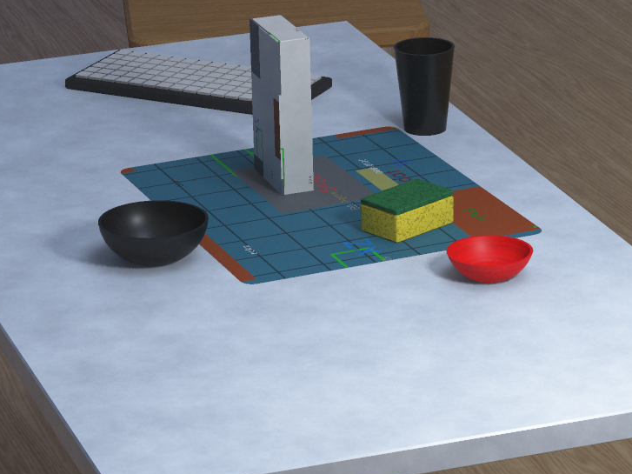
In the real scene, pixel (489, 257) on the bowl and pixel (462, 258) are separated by 3 cm, point to point.
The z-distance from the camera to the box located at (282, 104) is 335 cm.
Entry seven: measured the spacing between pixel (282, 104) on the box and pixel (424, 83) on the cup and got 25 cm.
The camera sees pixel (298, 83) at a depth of 337 cm.
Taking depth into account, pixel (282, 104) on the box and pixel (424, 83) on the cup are 25 cm apart.
